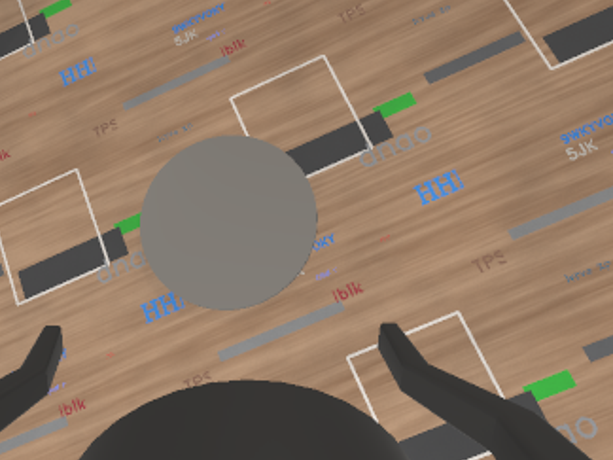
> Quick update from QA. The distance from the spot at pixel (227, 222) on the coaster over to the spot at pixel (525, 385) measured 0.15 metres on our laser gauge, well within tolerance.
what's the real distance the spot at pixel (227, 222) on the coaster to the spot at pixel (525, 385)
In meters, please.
0.15
